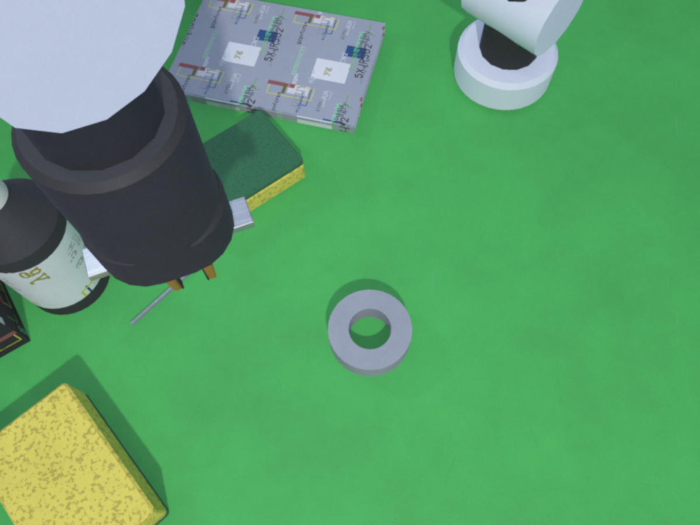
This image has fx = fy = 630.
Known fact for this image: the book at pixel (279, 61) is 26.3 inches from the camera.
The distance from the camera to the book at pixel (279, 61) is 26.3 inches.
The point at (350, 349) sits 20.6 inches from the camera.
